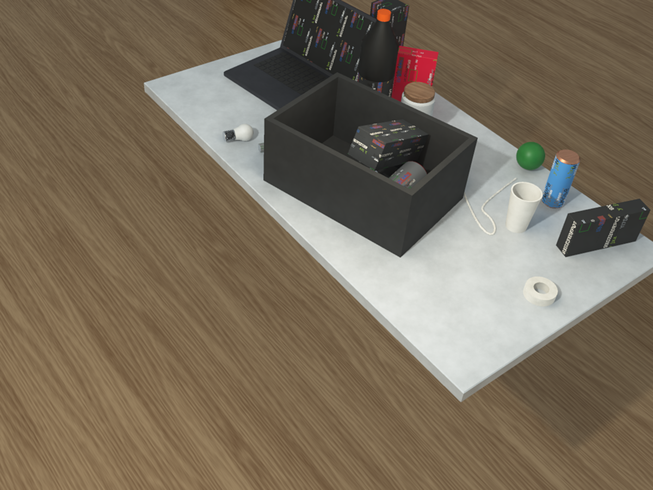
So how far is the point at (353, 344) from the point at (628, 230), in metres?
1.01
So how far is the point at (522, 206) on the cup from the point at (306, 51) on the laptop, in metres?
0.81
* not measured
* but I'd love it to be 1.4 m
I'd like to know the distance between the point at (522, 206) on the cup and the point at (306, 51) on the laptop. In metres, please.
0.81
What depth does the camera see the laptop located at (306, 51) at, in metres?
2.13
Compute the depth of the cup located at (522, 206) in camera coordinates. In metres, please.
1.64
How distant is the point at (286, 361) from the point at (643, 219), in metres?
1.14
